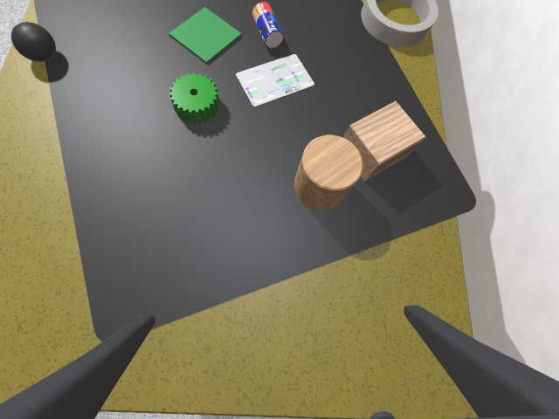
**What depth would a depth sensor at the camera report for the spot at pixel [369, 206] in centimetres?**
34.4

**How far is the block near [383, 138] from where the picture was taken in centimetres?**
32

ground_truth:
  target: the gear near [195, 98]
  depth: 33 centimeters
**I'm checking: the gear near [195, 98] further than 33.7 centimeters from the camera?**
no

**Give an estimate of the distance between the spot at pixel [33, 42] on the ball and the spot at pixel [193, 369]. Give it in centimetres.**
37

